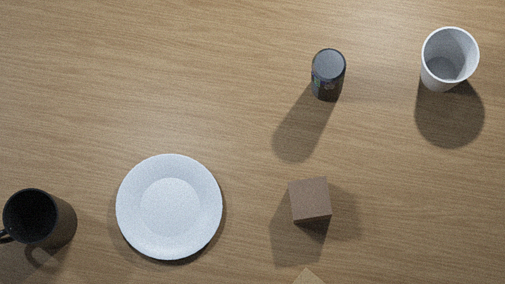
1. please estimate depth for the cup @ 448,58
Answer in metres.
approx. 1.46 metres
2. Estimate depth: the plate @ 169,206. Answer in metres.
approx. 1.44 metres
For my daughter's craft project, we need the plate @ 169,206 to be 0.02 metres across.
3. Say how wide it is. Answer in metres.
approx. 0.17 metres
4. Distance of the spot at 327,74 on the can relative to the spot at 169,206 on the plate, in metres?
approx. 0.34 metres
